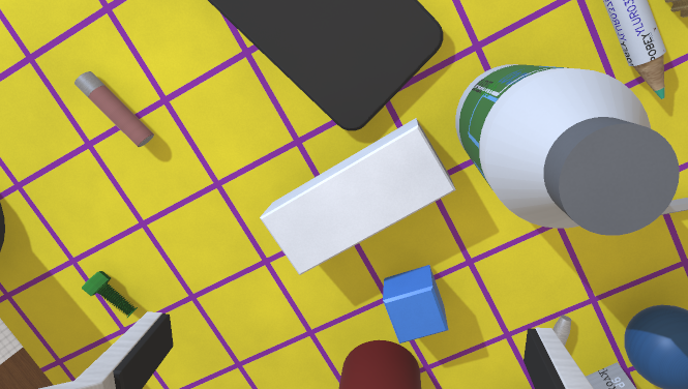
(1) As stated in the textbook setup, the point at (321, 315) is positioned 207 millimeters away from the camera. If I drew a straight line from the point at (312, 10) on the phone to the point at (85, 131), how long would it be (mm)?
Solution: 108 millimeters
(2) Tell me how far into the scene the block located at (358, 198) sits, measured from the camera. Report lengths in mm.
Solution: 167 millimeters
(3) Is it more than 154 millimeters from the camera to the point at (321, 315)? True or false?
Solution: true
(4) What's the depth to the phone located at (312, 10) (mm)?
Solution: 163 millimeters
